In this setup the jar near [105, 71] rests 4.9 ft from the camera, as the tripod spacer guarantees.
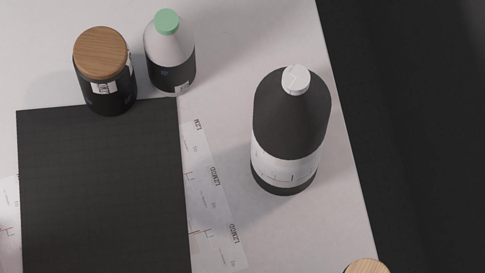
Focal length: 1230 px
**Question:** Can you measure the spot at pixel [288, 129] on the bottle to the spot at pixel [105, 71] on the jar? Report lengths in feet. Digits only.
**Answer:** 0.9

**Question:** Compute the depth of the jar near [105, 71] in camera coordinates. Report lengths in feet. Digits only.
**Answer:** 4.9

